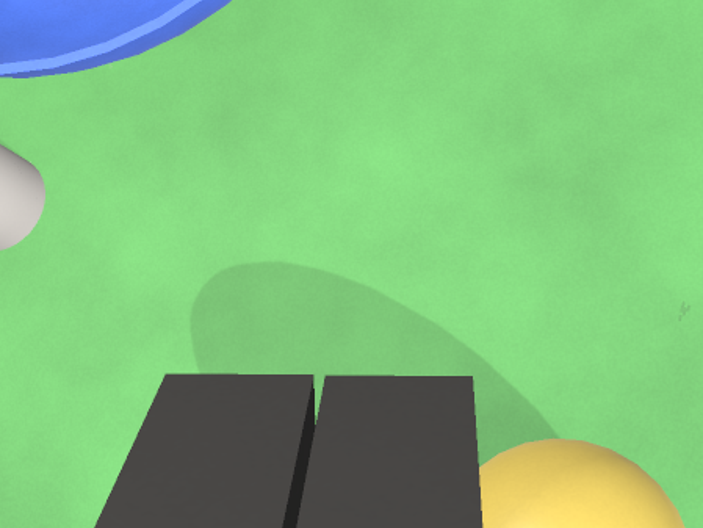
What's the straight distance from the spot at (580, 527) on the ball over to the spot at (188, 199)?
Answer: 6.2 inches
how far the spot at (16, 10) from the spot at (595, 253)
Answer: 7.6 inches
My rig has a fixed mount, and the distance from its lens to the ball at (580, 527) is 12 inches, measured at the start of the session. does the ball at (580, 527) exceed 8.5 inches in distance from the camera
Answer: yes
